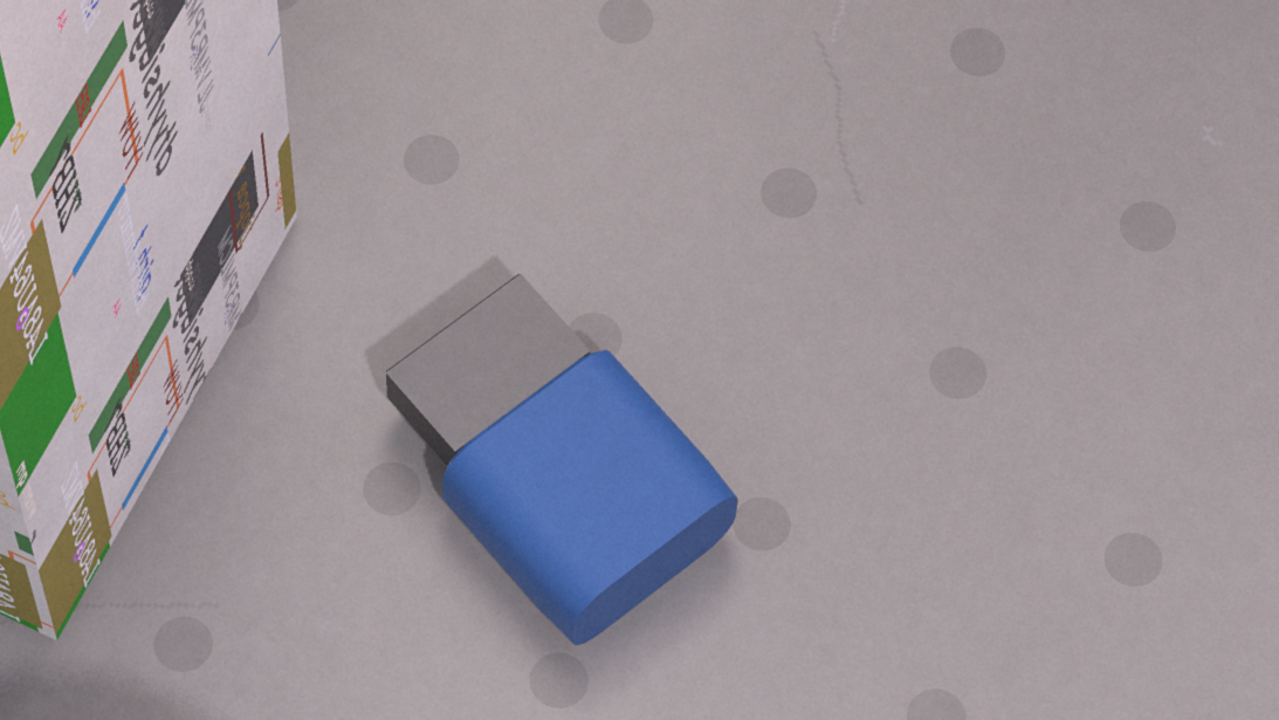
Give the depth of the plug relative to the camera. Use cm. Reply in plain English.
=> Close to 49.1 centimeters.
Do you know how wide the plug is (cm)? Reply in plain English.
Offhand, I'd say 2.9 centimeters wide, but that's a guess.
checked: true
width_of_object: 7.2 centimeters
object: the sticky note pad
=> About 2.7 centimeters across.
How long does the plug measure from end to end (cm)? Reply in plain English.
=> My estimate is 4.1 centimeters.
